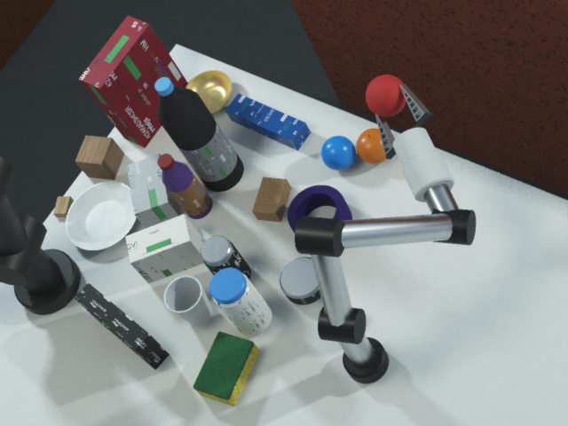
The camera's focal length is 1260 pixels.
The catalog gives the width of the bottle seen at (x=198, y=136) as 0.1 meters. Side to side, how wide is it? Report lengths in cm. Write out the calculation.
Physical size = 10.0 cm (your figure)
So the width is 10.0 cm.
